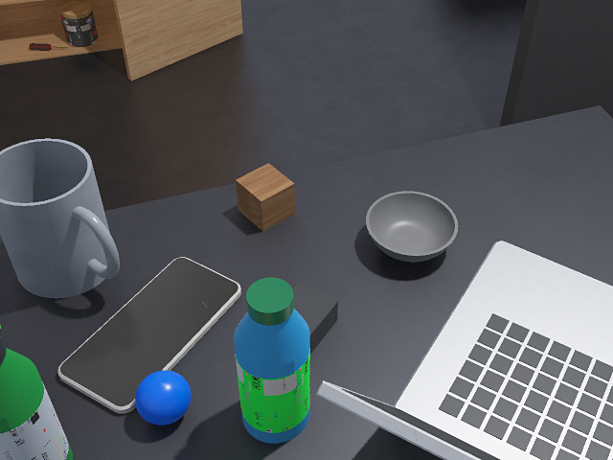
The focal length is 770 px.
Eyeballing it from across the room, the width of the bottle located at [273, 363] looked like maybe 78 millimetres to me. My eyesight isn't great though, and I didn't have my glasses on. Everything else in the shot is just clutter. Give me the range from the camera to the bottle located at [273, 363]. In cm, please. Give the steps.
Actual span ~ 5.0 cm
Edges: (236, 360), (309, 360)
Span in the image = 309 - 236 = 73 px
Distance = focal length * actual span / span in the image = 770 * 5.0 / 73 = 52.7 cm
